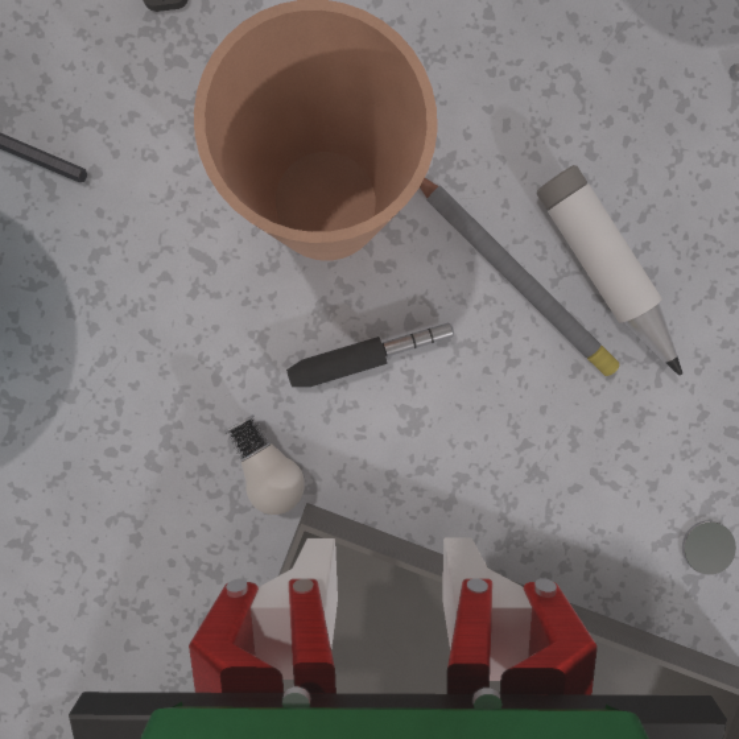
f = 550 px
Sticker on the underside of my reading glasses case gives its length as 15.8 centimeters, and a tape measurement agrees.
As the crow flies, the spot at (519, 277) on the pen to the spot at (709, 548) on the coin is 14.3 centimeters.
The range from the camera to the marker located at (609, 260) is 22 centimeters.
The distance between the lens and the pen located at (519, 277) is 22.9 centimeters.
